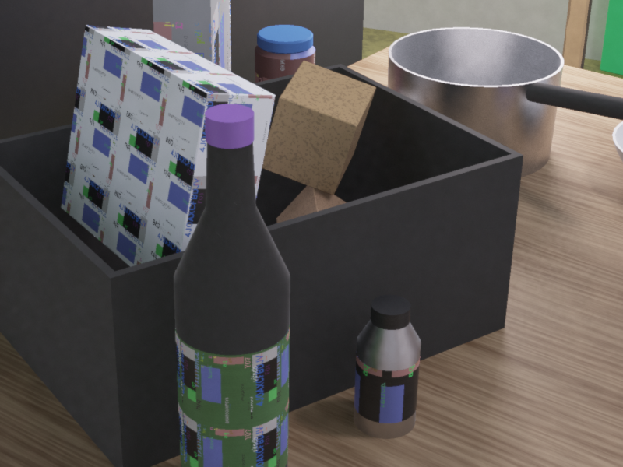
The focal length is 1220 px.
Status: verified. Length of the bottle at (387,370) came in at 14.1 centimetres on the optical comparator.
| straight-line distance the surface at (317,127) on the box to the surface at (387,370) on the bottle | 29 centimetres |
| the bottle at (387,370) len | 14.1 centimetres |
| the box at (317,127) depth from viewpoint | 128.7 centimetres |
